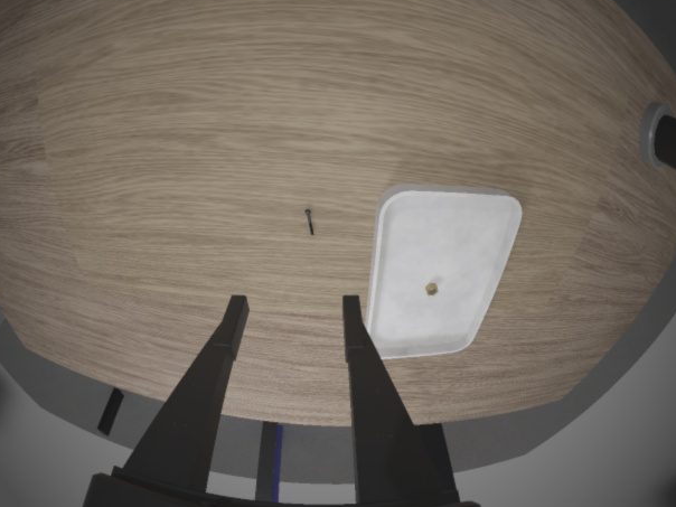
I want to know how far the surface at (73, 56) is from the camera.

That's 14.9 cm.

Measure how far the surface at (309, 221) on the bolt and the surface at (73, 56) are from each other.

It comes to 29.9 cm.

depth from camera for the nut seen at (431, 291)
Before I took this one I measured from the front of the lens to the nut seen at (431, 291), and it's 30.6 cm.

From what you told me, 30.6 cm.

